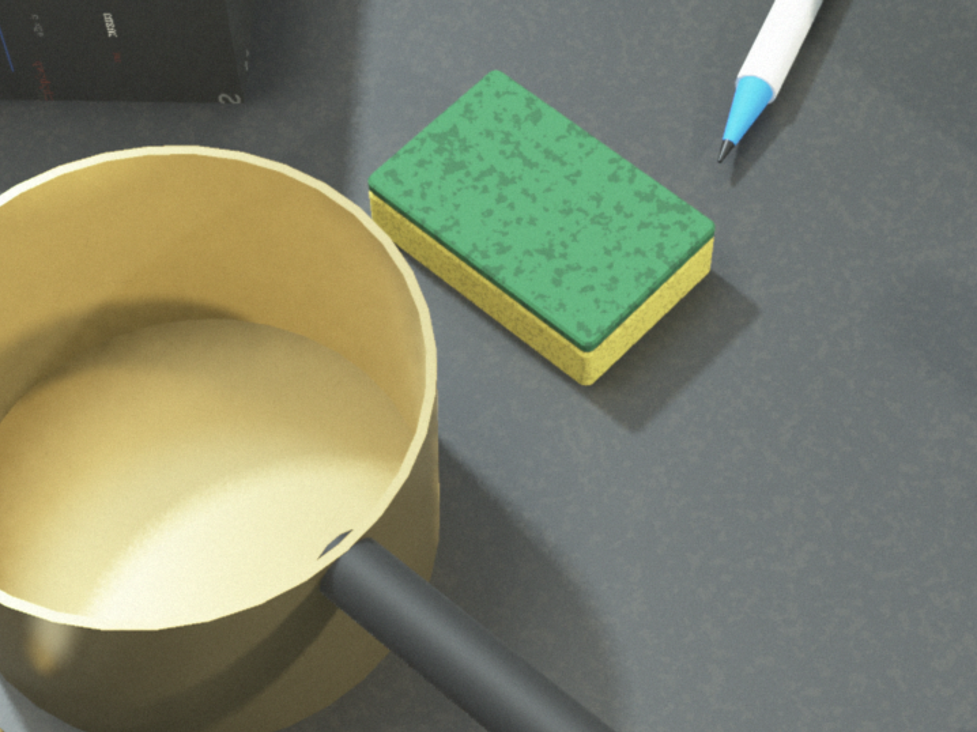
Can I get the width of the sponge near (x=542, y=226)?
~7.3 centimetres
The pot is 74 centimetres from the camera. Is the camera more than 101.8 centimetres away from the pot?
nope
